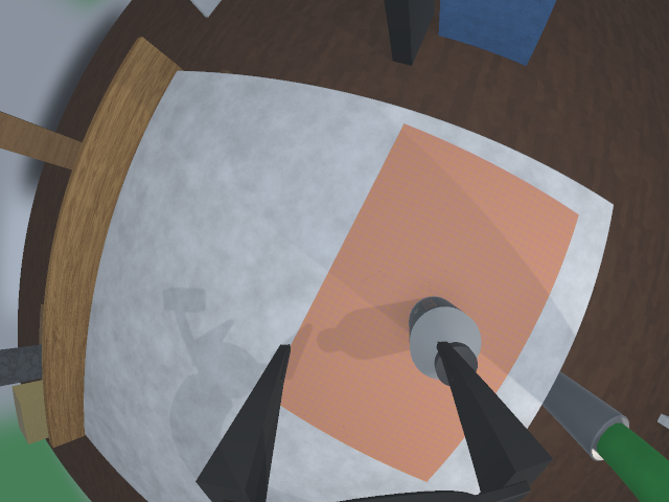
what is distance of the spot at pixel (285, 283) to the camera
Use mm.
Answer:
432
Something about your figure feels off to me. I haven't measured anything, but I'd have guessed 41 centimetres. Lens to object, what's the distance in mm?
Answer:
432
